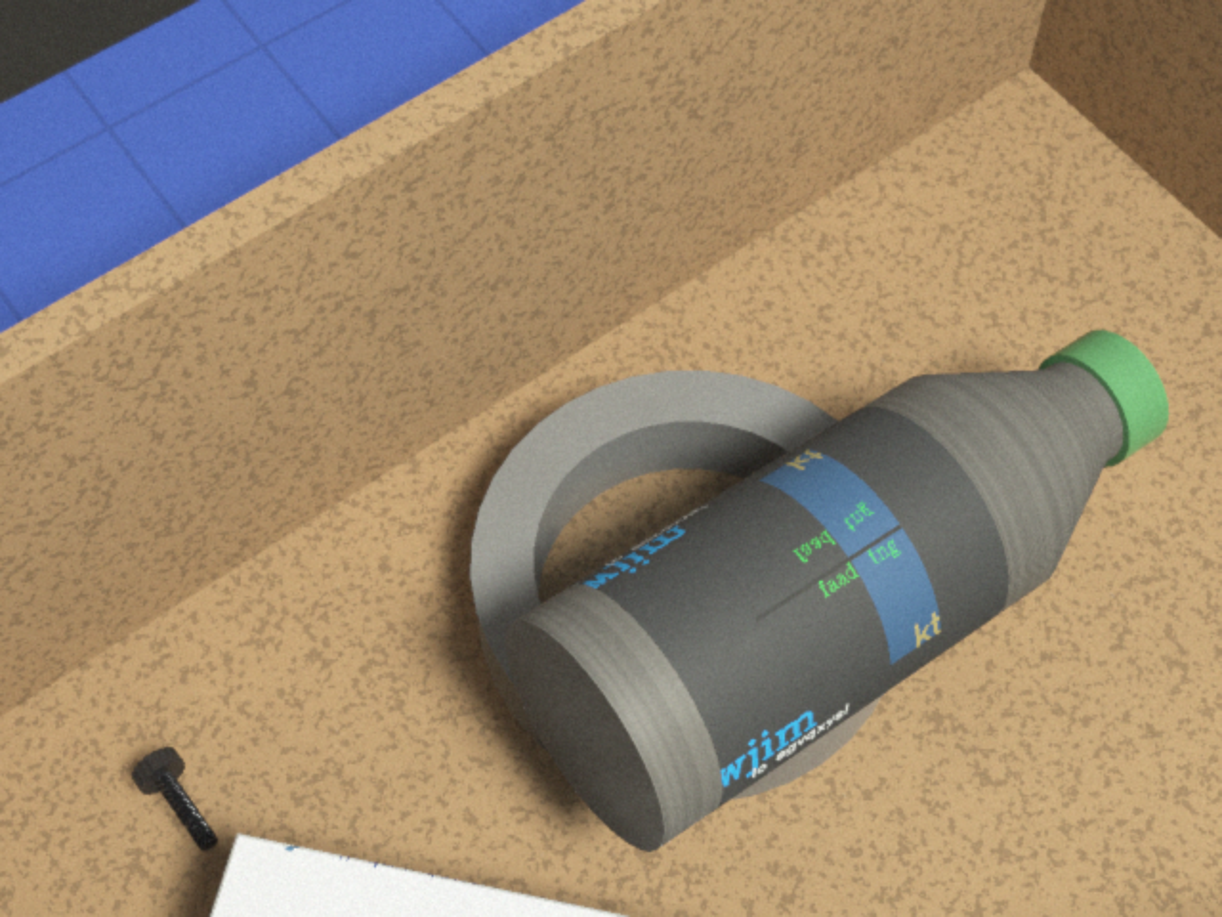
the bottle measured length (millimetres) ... 164
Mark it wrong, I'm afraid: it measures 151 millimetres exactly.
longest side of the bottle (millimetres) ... 151
